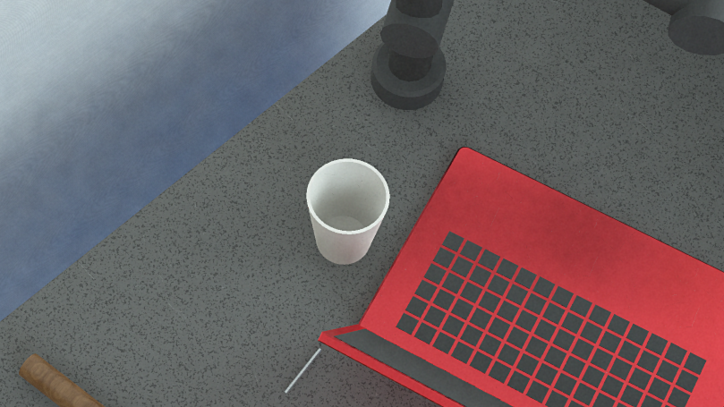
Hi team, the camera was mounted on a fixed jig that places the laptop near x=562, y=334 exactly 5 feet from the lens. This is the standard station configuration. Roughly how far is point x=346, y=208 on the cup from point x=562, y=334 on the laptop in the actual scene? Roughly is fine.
About 1 foot
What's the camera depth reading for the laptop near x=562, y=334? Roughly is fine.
5 feet
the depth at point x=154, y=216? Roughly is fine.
About 5 feet
